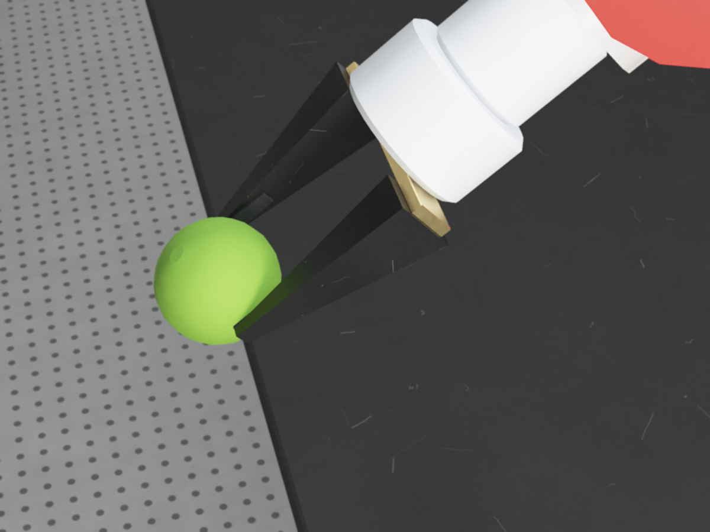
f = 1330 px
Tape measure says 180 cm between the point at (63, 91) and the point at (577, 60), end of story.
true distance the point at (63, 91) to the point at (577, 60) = 180 cm
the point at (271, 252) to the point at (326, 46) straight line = 58.4 cm
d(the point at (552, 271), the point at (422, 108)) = 40.2 cm
